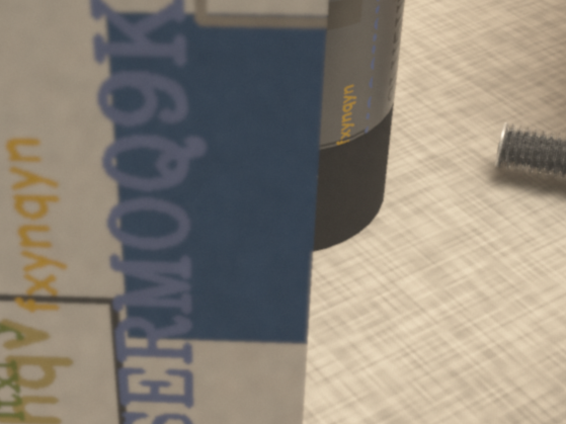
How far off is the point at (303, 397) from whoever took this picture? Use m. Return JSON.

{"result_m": 0.167}

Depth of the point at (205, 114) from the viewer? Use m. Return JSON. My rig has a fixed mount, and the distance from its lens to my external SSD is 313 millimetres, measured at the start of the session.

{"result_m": 0.137}

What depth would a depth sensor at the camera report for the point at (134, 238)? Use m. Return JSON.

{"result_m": 0.149}

